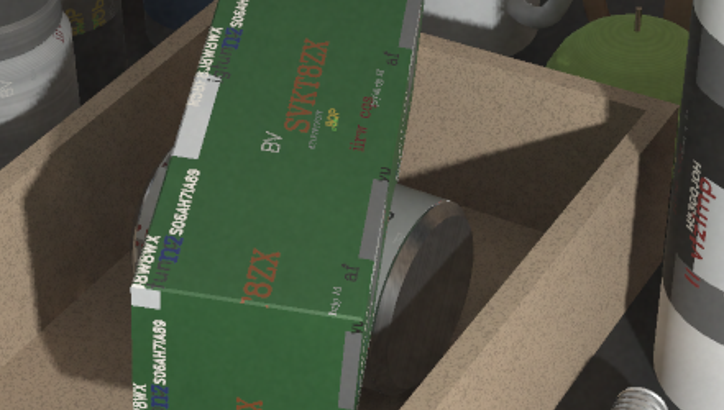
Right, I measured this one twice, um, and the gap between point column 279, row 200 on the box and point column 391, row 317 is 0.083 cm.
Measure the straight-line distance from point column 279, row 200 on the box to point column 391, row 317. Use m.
0.083 cm can't be right. It looks like about 0.083 m.

